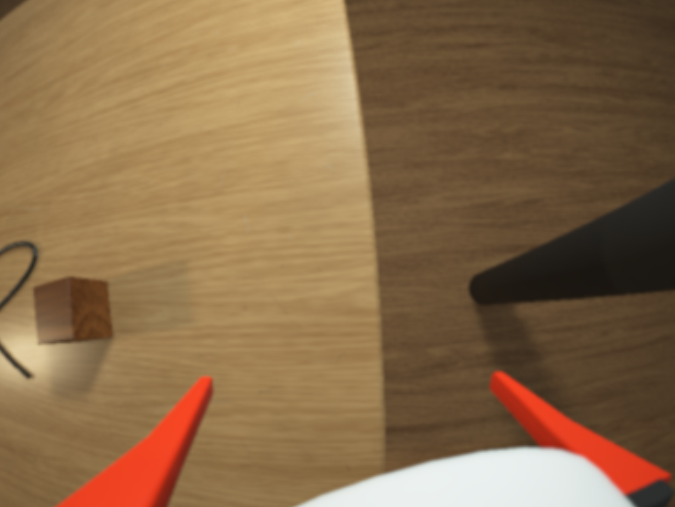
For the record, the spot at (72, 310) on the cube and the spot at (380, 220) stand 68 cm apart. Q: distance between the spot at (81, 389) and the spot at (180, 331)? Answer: 8 cm
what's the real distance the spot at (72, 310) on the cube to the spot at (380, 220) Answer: 68 cm
